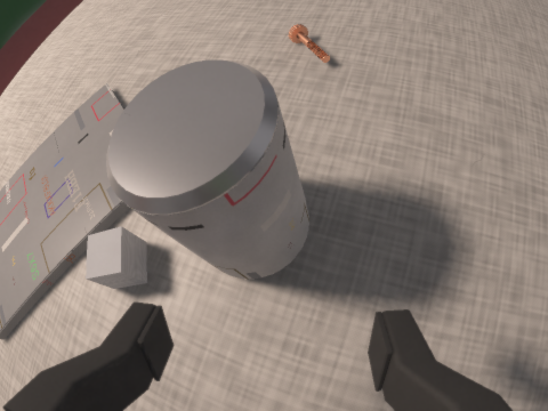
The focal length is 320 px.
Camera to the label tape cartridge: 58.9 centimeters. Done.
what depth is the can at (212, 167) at 10.1 centimeters.
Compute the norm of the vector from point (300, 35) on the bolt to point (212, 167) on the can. 22.5 centimeters.
